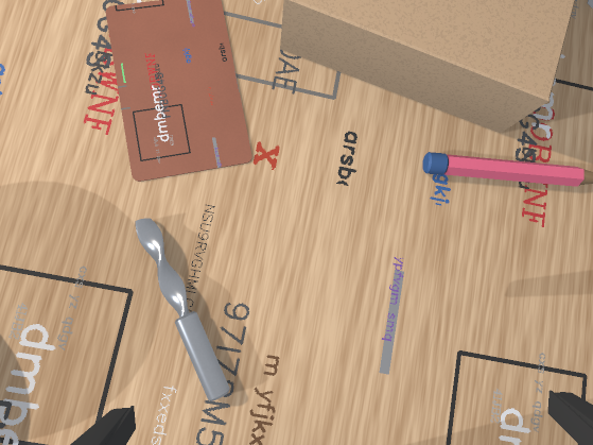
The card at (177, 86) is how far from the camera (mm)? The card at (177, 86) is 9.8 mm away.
About 202 mm, going by the photo. Is 9.8 mm a typo?

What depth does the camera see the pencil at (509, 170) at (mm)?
approx. 199 mm

